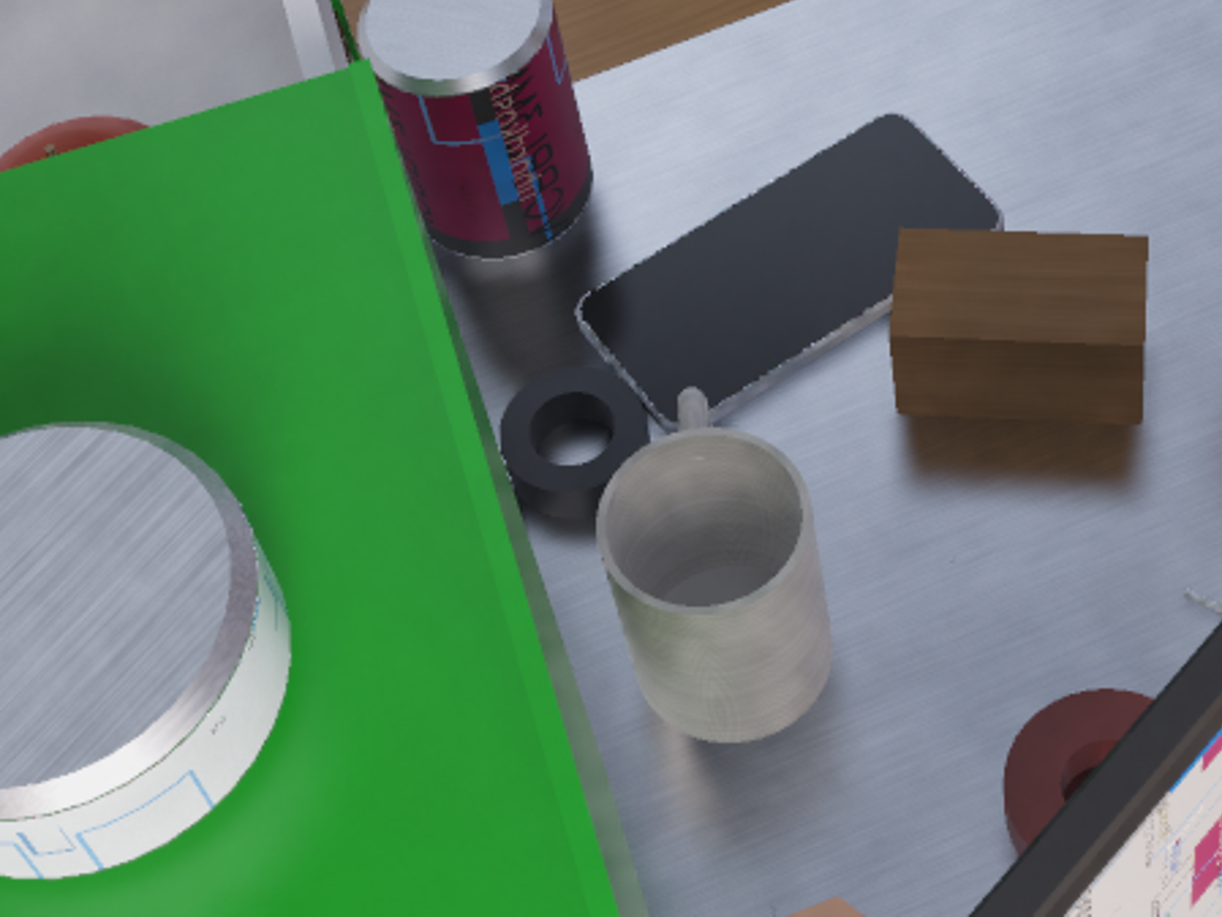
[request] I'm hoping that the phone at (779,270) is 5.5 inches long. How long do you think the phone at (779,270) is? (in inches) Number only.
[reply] 6.3
